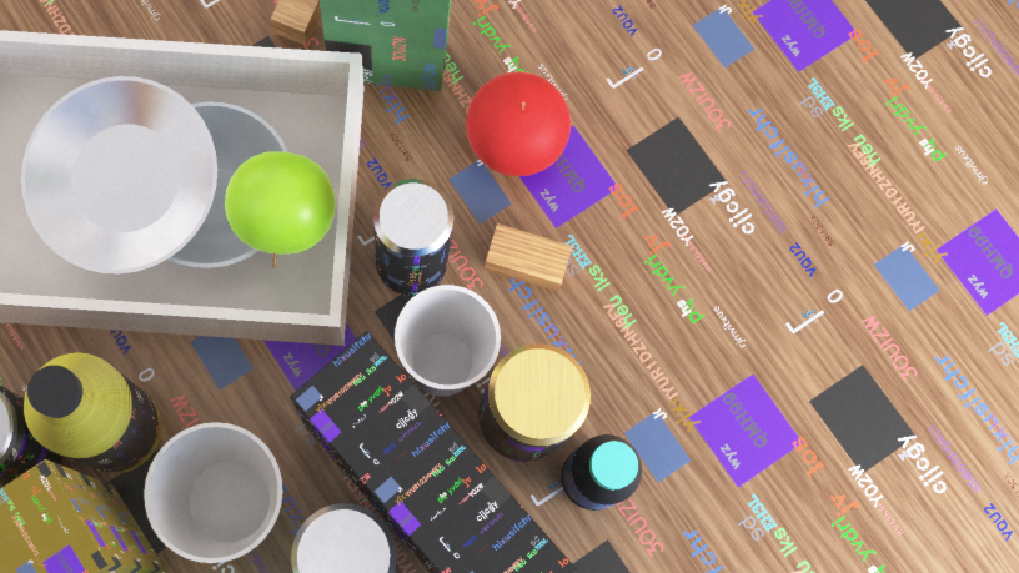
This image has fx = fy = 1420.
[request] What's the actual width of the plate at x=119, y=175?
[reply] approx. 14 cm
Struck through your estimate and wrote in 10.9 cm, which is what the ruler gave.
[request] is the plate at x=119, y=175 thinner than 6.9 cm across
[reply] no
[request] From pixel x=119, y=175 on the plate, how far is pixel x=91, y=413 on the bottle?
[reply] approx. 16.7 cm
